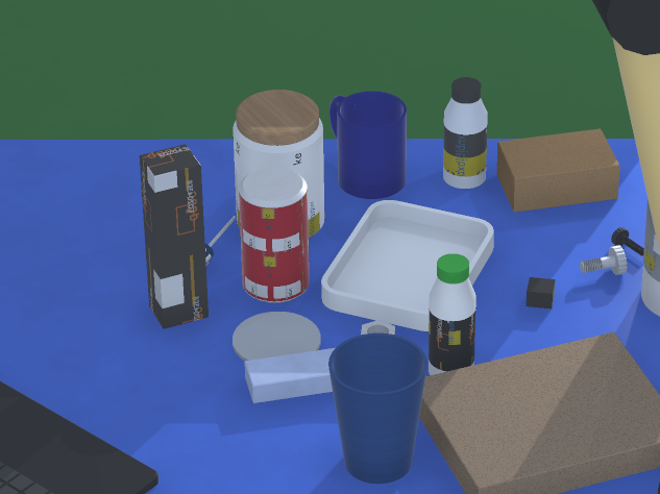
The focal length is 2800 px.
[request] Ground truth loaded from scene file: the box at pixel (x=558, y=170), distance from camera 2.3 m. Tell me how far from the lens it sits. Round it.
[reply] 2.3 m
